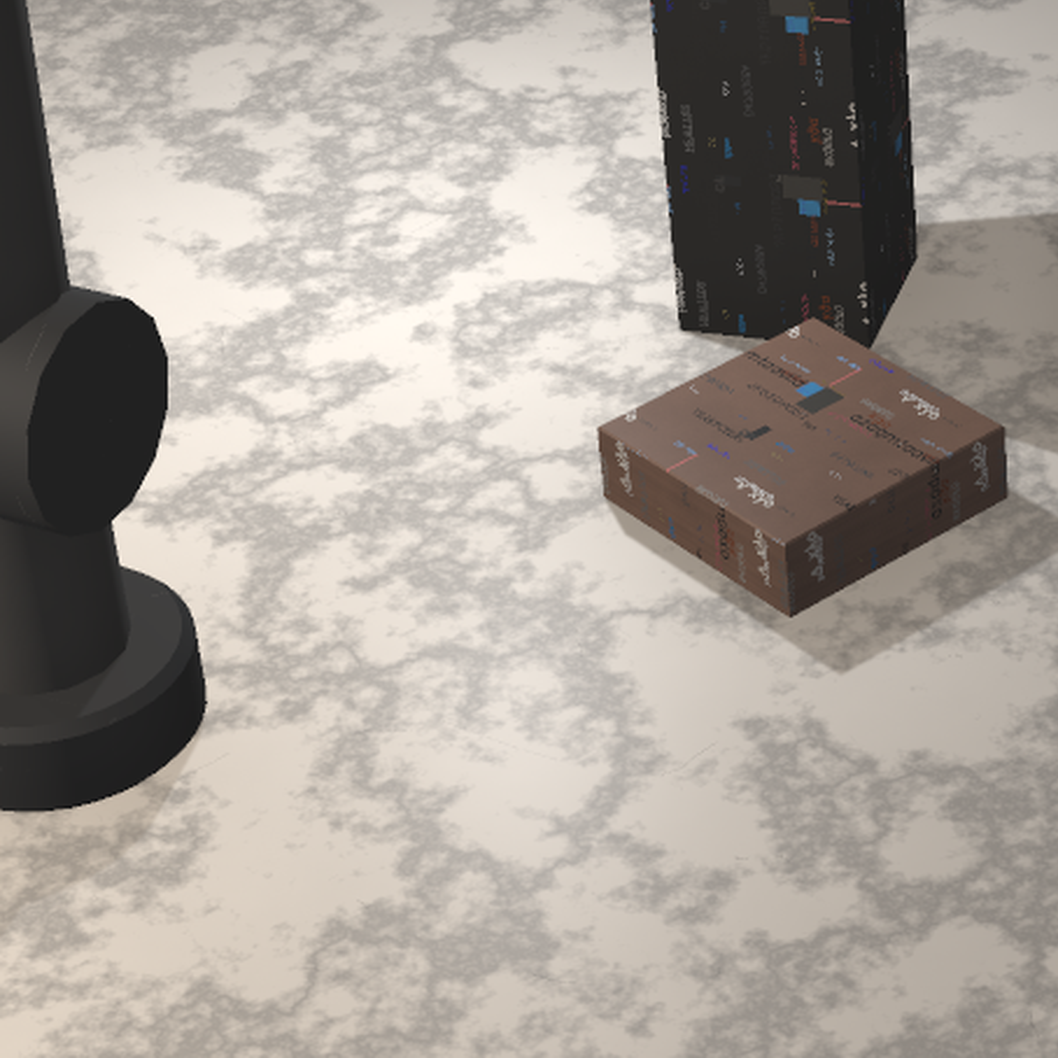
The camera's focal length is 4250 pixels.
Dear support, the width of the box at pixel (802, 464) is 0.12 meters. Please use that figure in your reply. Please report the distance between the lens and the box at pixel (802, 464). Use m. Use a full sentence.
Seen from the camera, the box at pixel (802, 464) lies at a depth of 1.61 meters.

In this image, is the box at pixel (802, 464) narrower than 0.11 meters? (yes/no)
No

